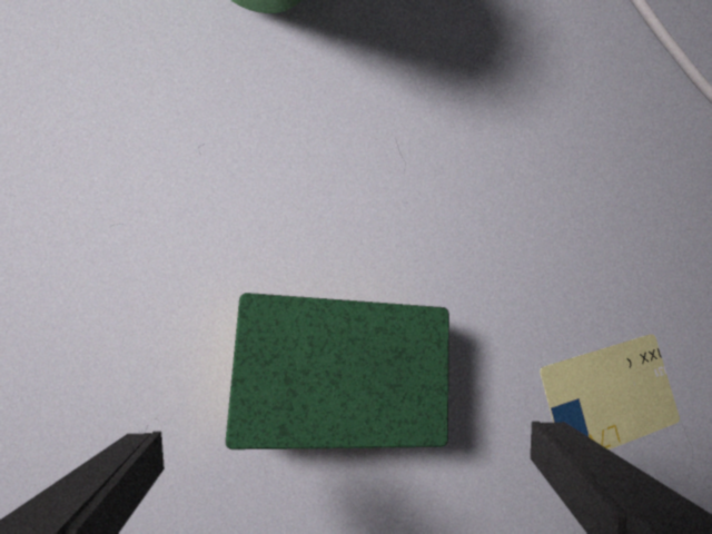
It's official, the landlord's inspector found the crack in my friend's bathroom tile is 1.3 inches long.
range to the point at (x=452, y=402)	8.6 inches.
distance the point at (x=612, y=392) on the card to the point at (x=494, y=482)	3.5 inches.
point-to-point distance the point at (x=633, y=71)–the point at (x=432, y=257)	8.2 inches.
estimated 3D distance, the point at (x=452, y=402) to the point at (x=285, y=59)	8 inches.
